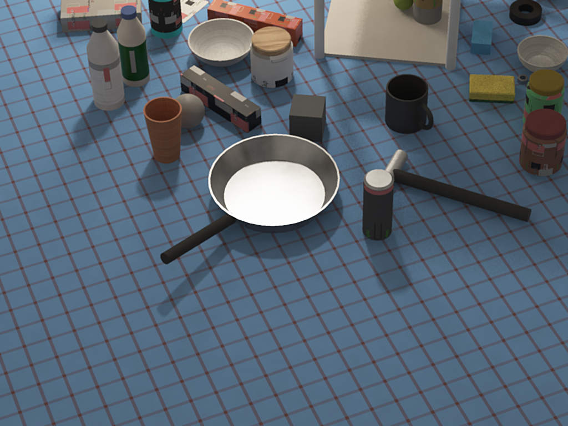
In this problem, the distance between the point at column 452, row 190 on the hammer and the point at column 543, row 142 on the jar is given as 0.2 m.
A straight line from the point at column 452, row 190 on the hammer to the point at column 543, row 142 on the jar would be 0.2 m long.
